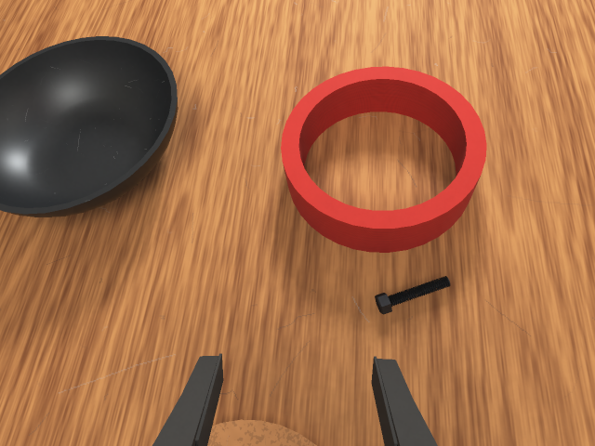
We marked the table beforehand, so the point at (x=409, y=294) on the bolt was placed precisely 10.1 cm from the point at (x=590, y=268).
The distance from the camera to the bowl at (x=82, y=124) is 33.4 cm.
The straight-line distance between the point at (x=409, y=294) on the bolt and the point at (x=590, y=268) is 10.1 cm.
